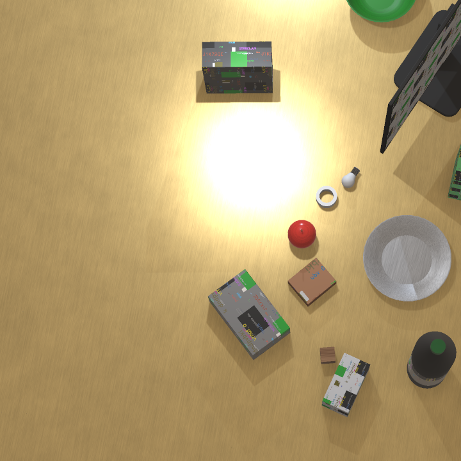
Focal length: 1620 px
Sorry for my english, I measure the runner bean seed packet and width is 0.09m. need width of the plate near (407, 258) Approximately 0.2m
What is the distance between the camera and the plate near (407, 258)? Approximately 3.62m
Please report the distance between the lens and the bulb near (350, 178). Approximately 3.64m
